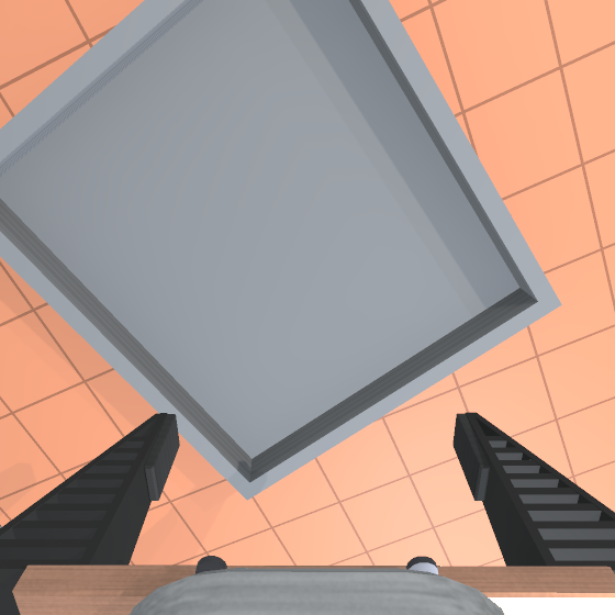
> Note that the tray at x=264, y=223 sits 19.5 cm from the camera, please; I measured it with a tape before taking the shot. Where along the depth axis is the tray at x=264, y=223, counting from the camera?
19.5 cm
